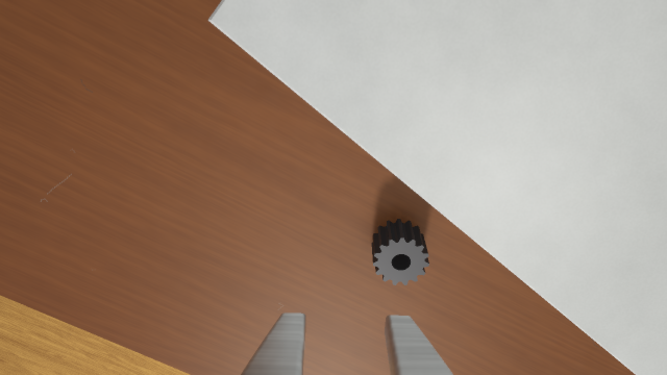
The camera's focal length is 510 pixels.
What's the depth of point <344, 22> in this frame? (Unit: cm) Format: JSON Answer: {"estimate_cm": 14.5}
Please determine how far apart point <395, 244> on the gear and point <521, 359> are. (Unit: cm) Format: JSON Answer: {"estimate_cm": 11}
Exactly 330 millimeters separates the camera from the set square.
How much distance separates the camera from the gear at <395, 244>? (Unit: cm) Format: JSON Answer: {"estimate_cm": 22.3}
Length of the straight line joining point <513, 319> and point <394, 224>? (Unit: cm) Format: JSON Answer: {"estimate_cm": 8.4}
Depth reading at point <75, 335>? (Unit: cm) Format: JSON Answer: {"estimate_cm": 148.5}
